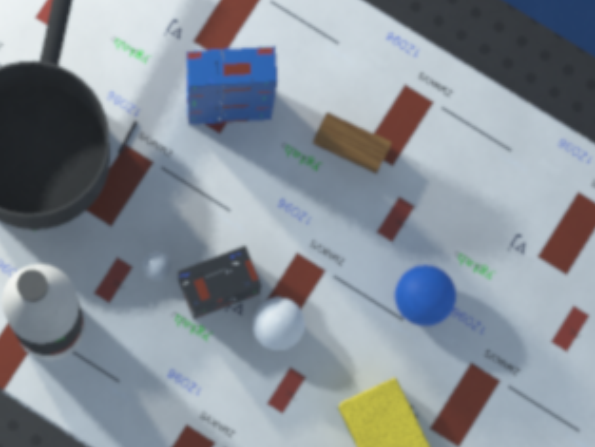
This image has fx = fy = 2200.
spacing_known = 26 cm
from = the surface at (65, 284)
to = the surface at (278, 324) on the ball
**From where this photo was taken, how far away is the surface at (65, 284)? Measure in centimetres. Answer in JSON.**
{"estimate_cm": 217}

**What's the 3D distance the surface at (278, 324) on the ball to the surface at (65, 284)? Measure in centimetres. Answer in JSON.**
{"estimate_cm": 26}

